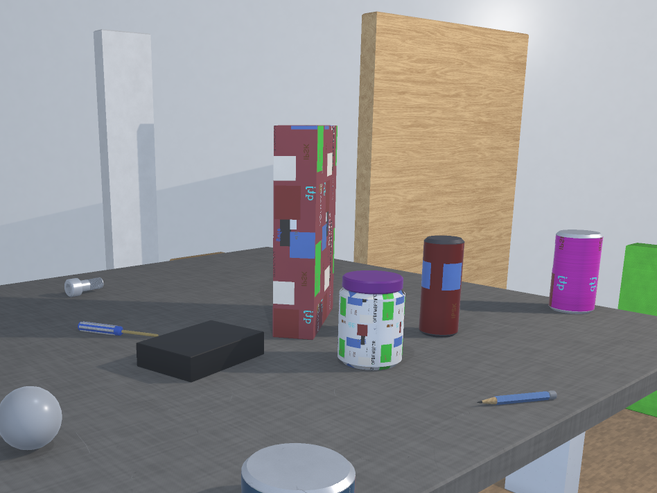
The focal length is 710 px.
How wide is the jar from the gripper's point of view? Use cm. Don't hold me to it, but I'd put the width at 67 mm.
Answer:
7.6
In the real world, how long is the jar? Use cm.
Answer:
11.8
